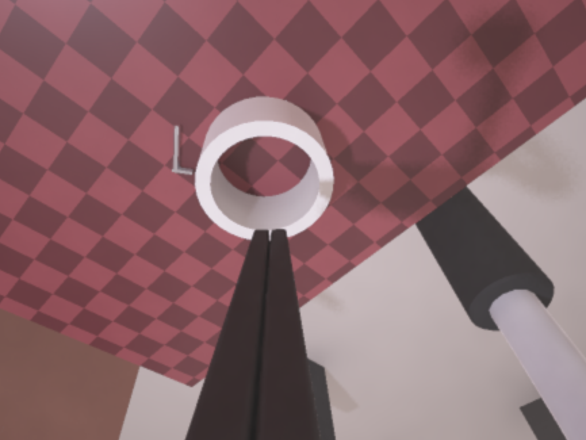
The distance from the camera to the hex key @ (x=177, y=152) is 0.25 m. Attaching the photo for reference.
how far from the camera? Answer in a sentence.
In camera coordinates, the hex key @ (x=177, y=152) has a depth of 0.25 m.
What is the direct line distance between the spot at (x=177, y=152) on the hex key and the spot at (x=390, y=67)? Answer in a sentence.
Measured in 3D, the distance from the spot at (x=177, y=152) on the hex key to the spot at (x=390, y=67) is 0.148 m.
